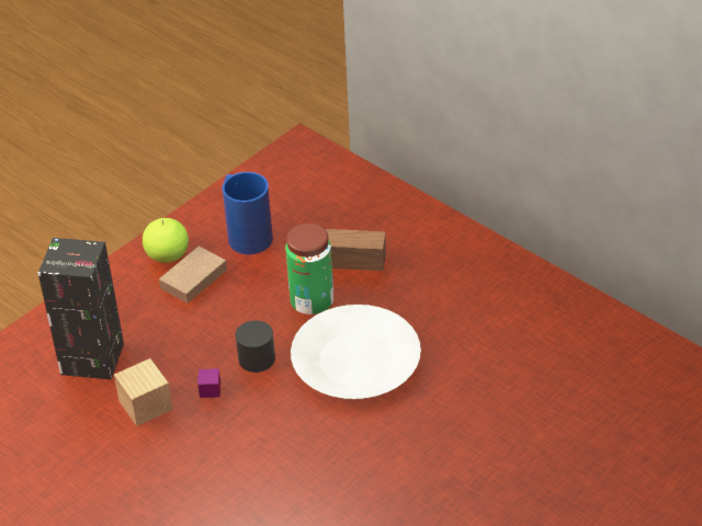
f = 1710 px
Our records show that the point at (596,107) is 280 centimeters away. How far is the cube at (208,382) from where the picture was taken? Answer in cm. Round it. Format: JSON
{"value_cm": 265}

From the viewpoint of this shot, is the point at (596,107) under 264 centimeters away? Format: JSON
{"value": false}

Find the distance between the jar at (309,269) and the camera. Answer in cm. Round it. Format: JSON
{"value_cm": 272}

